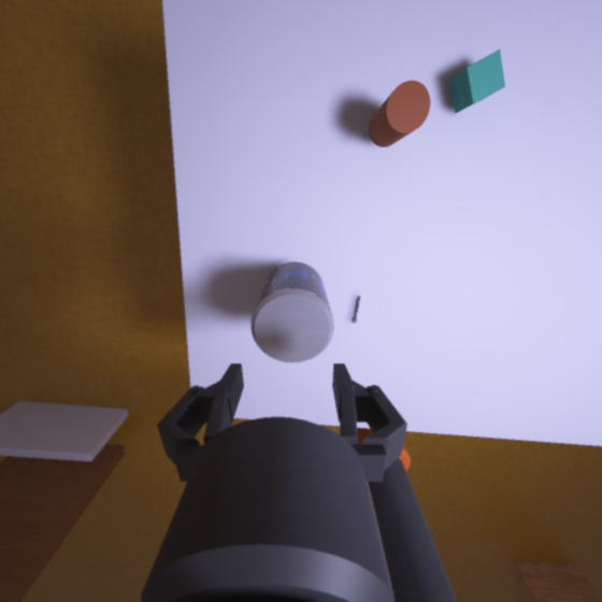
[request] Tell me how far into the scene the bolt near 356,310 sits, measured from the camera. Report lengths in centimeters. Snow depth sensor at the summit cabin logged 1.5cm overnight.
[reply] 32.3cm
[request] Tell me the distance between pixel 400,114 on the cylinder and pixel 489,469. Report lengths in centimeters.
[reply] 193.6cm
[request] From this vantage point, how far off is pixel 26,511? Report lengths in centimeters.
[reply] 103.8cm
